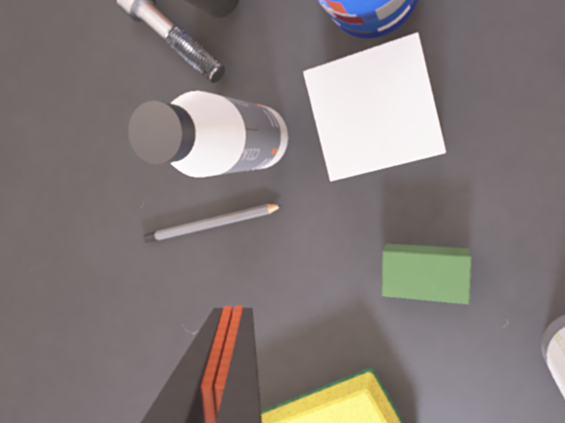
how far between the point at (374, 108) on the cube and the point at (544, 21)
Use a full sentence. Going straight from the point at (374, 108) on the cube to the point at (544, 21) covers 12.7 cm.
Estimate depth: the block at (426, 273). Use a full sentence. The block at (426, 273) sits 27.7 cm from the camera.
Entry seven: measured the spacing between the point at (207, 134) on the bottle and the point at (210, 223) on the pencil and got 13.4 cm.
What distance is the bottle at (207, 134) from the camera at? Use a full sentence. Measured from the camera, the bottle at (207, 134) is 22 cm away.
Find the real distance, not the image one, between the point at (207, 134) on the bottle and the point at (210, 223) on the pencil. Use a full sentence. As the crow flies, the point at (207, 134) on the bottle to the point at (210, 223) on the pencil is 13.4 cm.
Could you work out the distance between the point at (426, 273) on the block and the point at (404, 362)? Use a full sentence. Between the point at (426, 273) on the block and the point at (404, 362), the distance is 8.1 cm.
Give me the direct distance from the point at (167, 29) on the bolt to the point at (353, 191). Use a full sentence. The segment joining the point at (167, 29) on the bolt and the point at (353, 191) has a length of 18.3 cm.
